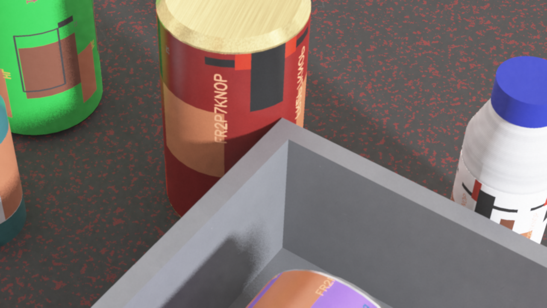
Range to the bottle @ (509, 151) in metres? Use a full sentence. Measured from the camera, the bottle @ (509, 151) is 0.446 metres away.
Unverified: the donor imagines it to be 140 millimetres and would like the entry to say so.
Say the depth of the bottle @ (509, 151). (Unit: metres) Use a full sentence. The camera depth at the bottle @ (509, 151) is 0.446 metres.
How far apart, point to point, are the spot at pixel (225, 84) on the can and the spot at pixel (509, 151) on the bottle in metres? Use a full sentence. The vector from the spot at pixel (225, 84) on the can to the spot at pixel (509, 151) on the bottle has a length of 0.12 metres.
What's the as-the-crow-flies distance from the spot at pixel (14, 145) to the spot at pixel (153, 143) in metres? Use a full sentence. The segment joining the spot at pixel (14, 145) and the spot at pixel (153, 143) has a length of 0.072 metres.
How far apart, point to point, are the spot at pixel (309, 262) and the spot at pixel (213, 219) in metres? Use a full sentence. Between the spot at pixel (309, 262) and the spot at pixel (213, 219), the distance is 0.089 metres.
